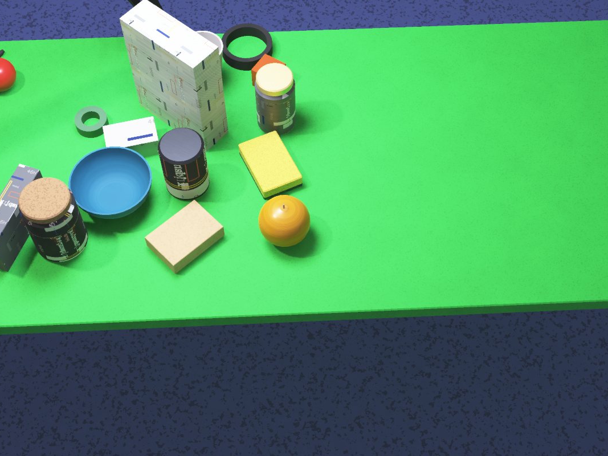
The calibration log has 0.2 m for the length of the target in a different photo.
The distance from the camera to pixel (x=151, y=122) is 1.6 m.
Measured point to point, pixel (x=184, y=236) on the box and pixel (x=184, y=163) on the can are 0.1 m apart.
